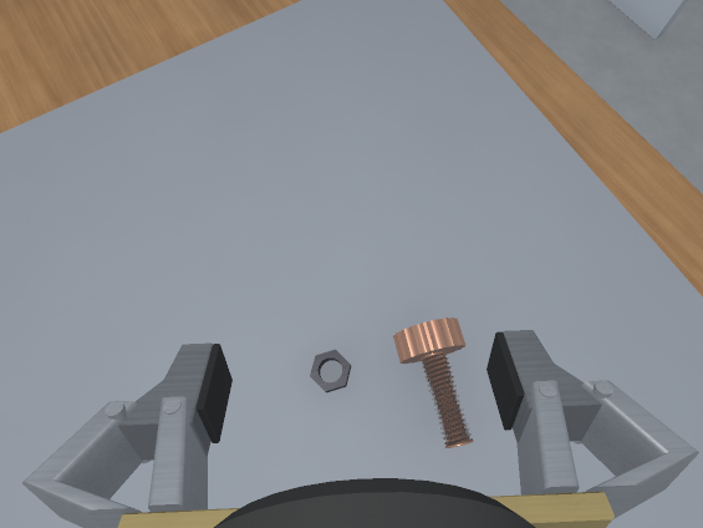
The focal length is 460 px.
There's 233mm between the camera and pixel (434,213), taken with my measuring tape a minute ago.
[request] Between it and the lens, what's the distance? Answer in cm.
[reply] 23.3 centimetres
